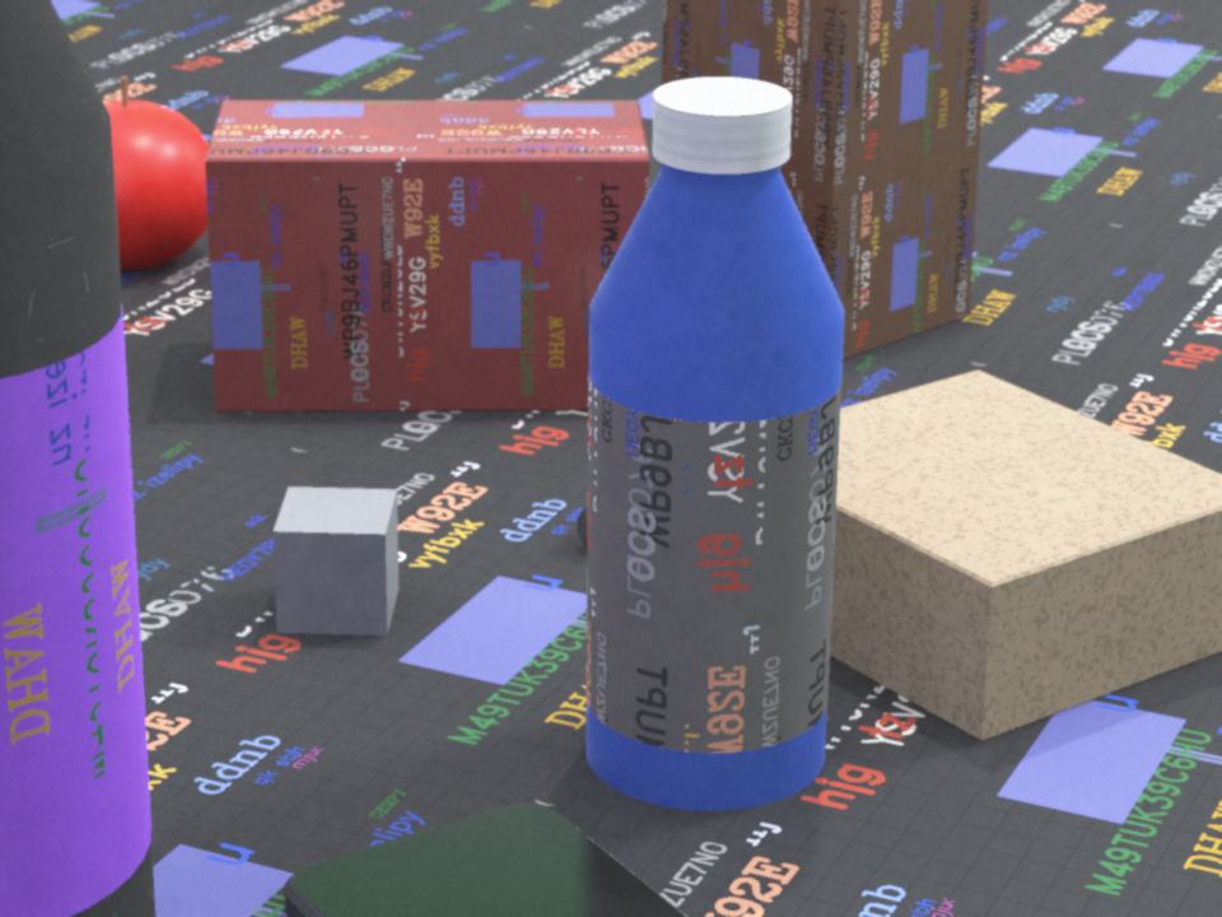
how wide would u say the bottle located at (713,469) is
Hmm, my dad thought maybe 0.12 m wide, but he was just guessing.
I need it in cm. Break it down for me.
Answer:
Distance from the camera ~ 66.5 cm
Edge pixels: (589, 442), (838, 446)
Size in pixels = sqrt((838 - 589)**2 + (446 - 442)**2) = 249 px
Focal length ~ 2970 px
Actual size = distance from the camera * size in pixels / focal length = 66.5 * 249 / 2970 = 5.6 cm
